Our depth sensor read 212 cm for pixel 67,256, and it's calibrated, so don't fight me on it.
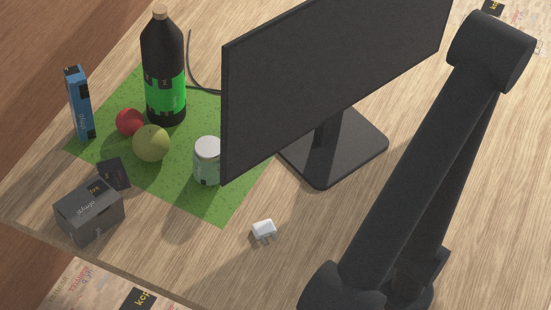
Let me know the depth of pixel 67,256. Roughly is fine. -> 212 cm.
